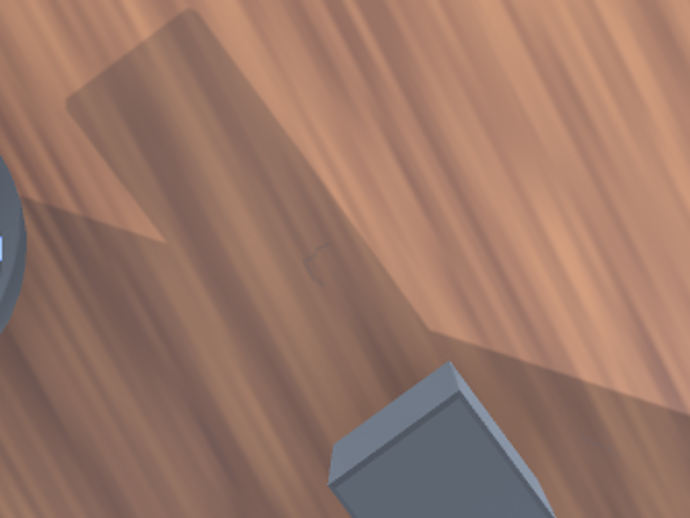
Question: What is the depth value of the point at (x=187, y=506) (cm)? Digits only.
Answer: 22.9

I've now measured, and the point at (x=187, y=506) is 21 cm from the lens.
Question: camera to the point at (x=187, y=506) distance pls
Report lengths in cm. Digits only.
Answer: 21

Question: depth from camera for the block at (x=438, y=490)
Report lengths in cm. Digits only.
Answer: 18.1

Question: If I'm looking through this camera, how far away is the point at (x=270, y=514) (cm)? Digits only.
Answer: 21

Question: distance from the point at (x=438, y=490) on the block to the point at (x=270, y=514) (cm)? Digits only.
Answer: 3.9

